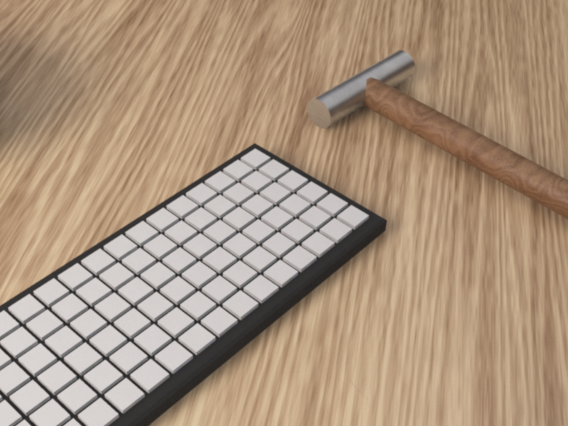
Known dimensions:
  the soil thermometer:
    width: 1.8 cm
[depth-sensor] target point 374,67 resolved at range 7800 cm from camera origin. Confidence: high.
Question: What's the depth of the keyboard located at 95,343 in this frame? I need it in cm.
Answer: It's roughly 50.2 cm from the lens.

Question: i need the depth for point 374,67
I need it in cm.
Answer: I think there's been a mix-up: it looks like 72 cm, not 7800 cm.

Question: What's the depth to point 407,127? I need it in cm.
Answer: 68.6 cm from the camera.

